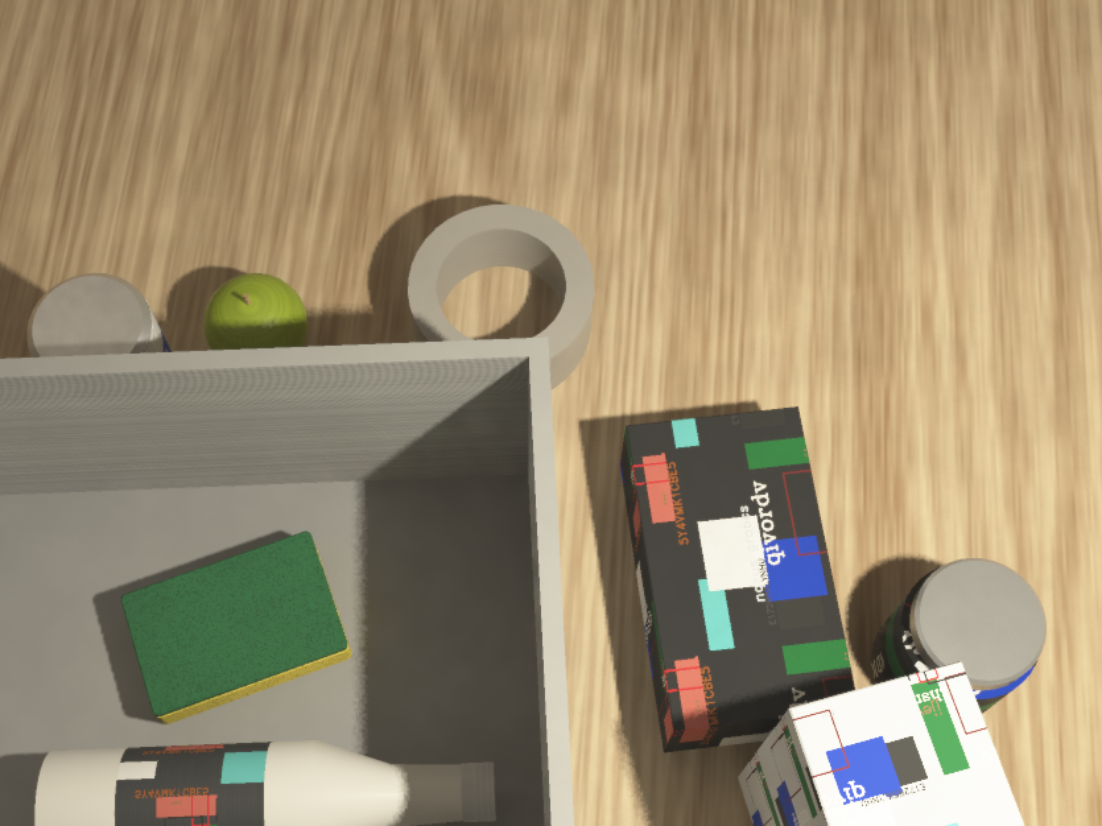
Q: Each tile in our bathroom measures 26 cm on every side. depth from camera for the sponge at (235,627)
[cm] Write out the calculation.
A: Actual size ≈ 11.0 cm
Endpoints: (137, 662), (332, 594)
Size in the image = √((332 − 137)² + (662 − 594)²) = 207 px
Focal length ≈ 1580 px
Distance from the camera = focal length × actual size / size in the image = 1580 × 11.0 / 207 = 84.0 cm
